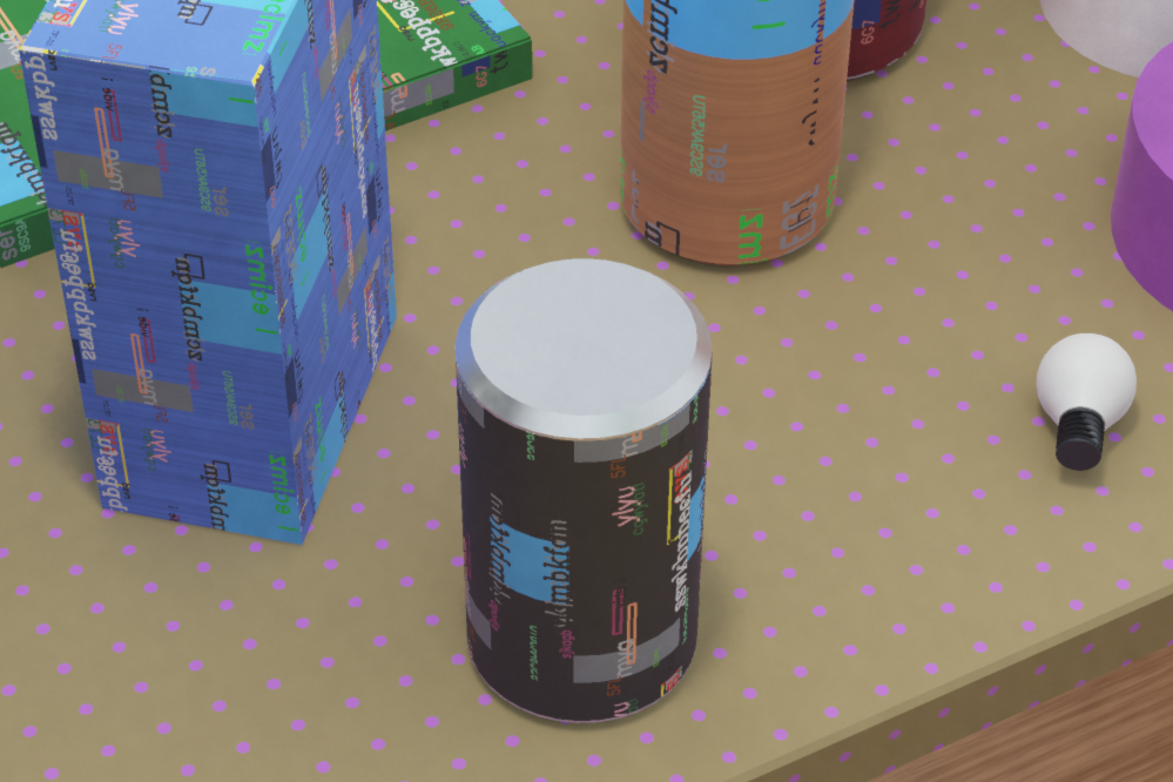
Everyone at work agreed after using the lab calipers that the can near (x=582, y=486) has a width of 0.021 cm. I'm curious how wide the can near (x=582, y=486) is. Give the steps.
0.021 cm can't be right, so I'll go by the picture.
Depth ≈ 73.0 cm
Endpoints: (462, 490), (703, 490)
Size in the image = 703 - 462 = 241 px
Focal length ≈ 2770 px
Actual size = depth × size in the image / focal length = 73.0 × 241 / 2770 = 6.4 cm
